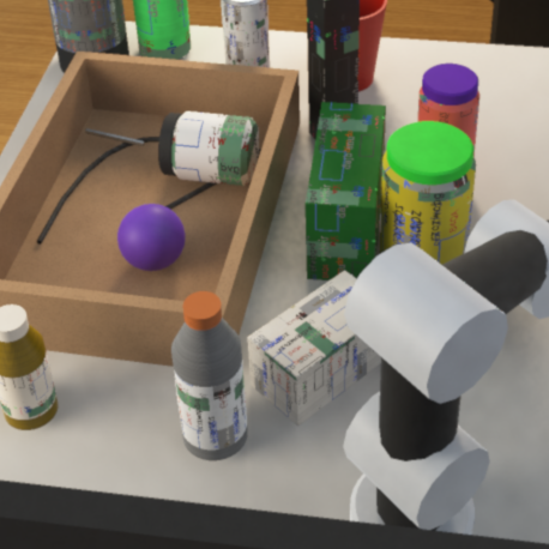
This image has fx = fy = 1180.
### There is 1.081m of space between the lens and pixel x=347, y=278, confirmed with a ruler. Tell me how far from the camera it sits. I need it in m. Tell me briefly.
Pixel x=347, y=278 is at a depth of 1.081m.

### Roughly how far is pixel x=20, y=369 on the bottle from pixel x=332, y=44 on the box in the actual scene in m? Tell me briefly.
The straight-line distance between pixel x=20, y=369 on the bottle and pixel x=332, y=44 on the box is 0.475m.

